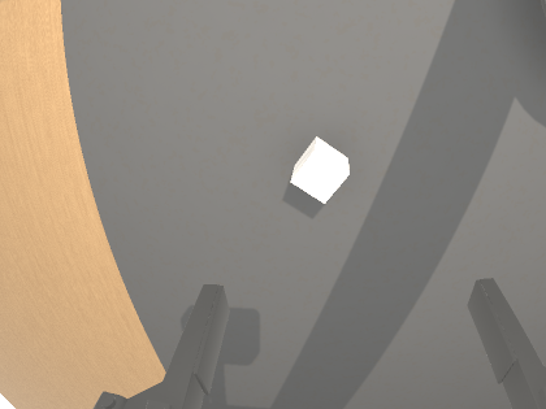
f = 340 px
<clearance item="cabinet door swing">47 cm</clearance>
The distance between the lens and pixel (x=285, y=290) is 30.4 cm.
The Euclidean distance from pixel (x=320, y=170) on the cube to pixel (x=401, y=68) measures 8.6 cm.
